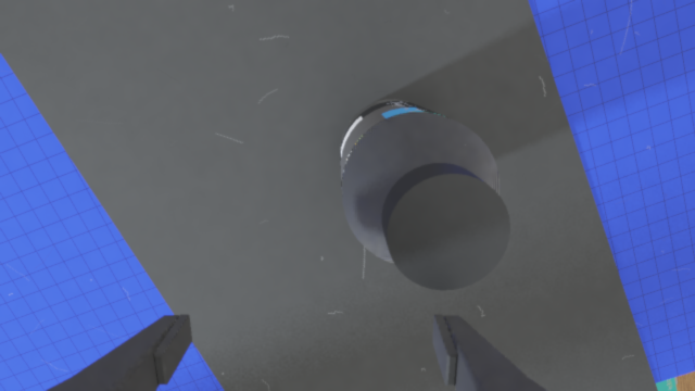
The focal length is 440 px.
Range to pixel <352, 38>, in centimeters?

20.4 centimeters

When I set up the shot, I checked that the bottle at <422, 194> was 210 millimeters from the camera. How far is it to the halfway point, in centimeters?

10.5 centimeters

